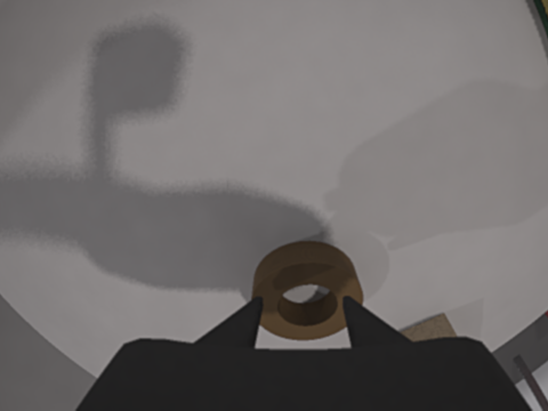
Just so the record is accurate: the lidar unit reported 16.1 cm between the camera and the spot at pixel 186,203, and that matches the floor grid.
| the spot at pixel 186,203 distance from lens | 16.1 cm |
